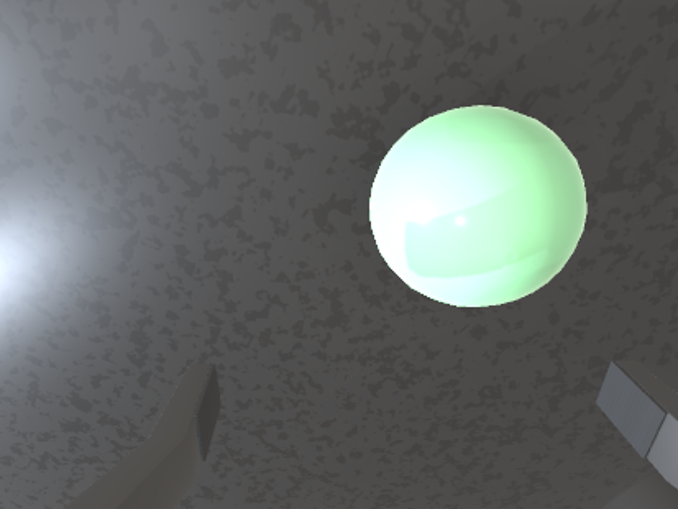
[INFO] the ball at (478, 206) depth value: 101mm
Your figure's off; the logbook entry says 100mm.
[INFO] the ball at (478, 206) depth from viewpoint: 100mm
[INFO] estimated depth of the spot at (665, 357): 217mm
